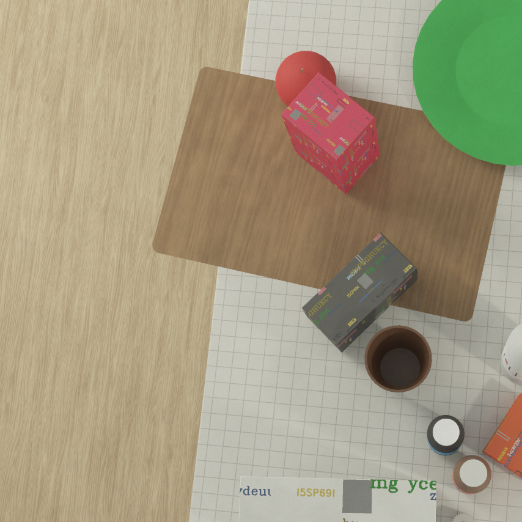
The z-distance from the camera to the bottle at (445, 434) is 140cm.
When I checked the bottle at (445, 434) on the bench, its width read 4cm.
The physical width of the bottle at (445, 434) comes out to 4cm.
